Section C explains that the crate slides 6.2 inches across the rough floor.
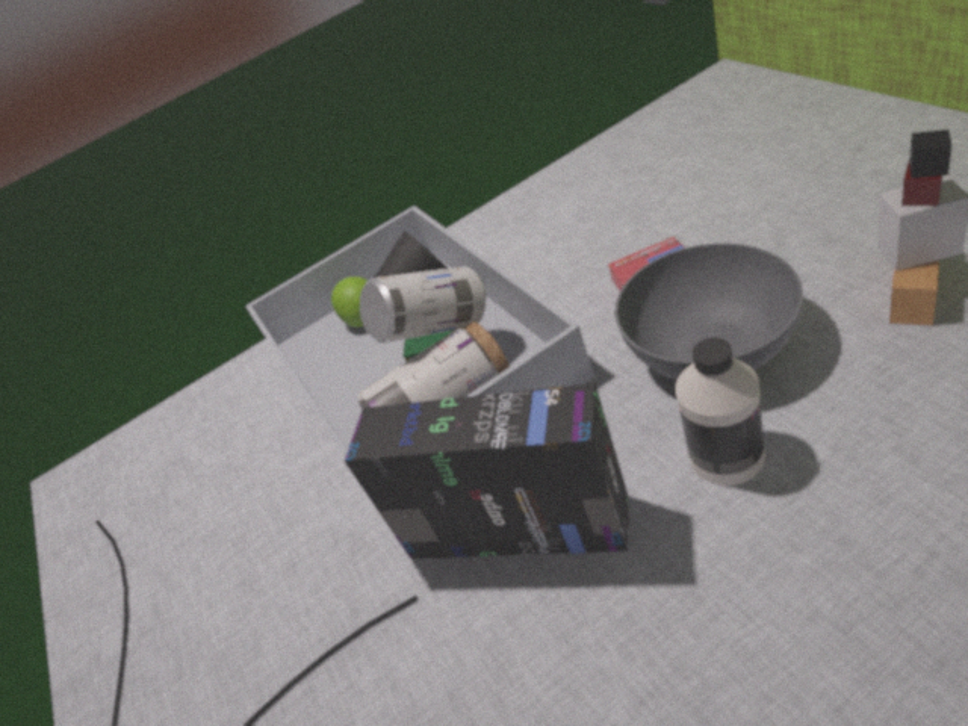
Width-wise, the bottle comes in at 2.4 inches.
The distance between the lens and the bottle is 23.1 inches.
